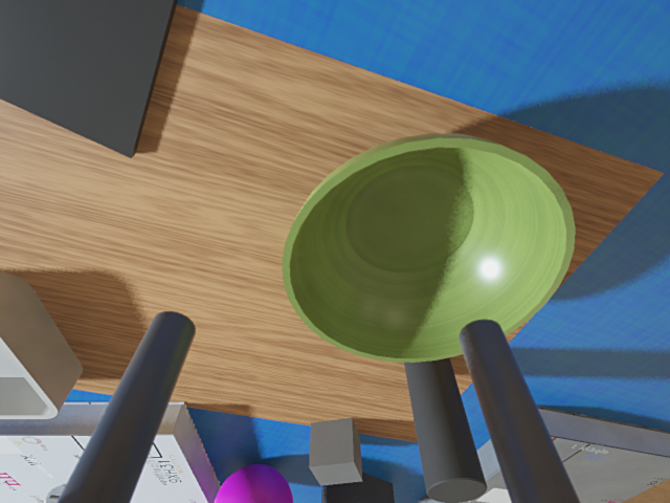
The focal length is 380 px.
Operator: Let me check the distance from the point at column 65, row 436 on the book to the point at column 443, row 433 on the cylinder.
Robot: approx 250 mm
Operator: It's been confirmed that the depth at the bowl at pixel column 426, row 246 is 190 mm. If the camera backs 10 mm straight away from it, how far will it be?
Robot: Going by the figure you gave, it's 200 mm.
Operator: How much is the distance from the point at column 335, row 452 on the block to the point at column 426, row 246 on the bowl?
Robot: It comes to 179 mm.
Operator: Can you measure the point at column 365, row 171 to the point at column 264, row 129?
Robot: Straight line: 45 mm.
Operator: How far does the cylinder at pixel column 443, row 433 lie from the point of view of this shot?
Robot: The camera is 200 mm from the cylinder at pixel column 443, row 433.
